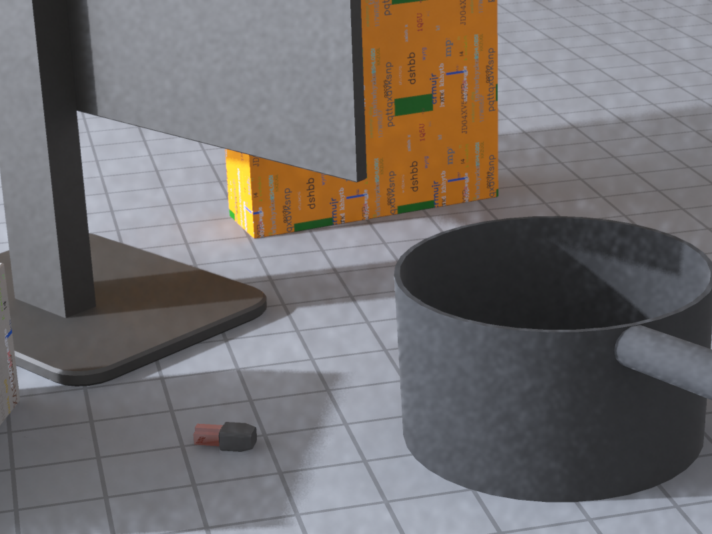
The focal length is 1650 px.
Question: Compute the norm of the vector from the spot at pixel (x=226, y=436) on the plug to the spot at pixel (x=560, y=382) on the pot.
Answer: About 19.5 centimeters

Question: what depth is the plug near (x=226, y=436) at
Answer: About 90 centimeters

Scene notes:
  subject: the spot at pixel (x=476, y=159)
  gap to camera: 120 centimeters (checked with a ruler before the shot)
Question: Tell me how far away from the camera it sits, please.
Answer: 120 centimeters

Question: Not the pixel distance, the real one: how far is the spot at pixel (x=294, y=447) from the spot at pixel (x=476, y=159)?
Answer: About 40.3 centimeters

